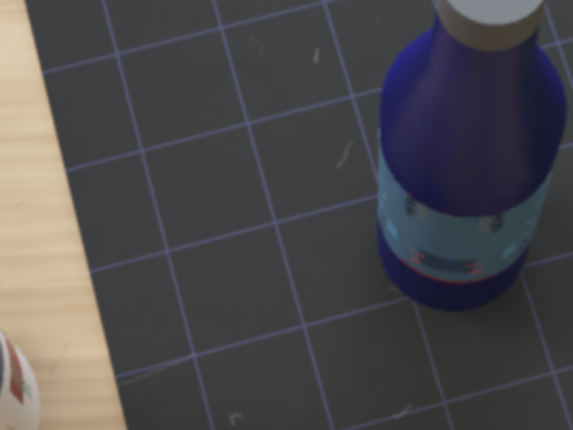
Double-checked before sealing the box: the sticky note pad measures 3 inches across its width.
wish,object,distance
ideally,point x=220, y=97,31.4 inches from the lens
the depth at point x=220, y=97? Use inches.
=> 27.3 inches
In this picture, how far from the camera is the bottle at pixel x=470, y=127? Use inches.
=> 19.8 inches
